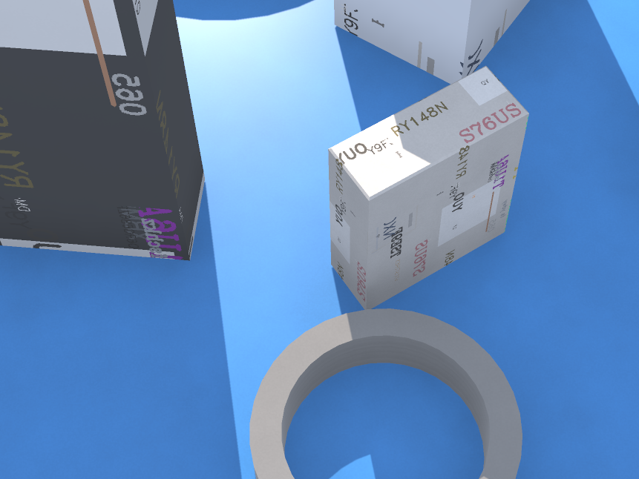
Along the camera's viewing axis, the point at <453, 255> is 50.5 cm out.
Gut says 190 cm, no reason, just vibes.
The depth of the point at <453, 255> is 50.5 cm.
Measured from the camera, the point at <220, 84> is 56.1 cm away.
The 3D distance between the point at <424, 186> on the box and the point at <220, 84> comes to 15.3 cm.
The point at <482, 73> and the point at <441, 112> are 2.4 cm apart.
